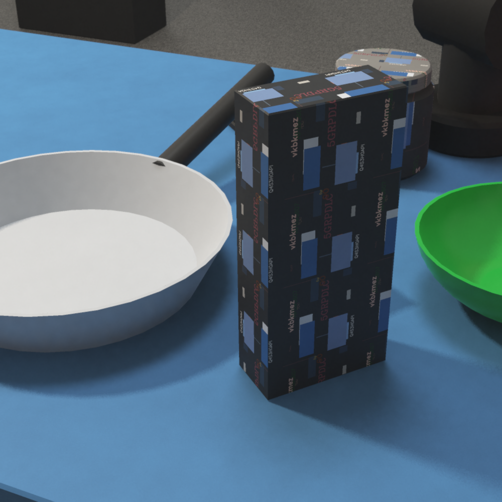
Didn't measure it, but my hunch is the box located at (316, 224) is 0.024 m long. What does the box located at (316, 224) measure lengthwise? around 0.188 m
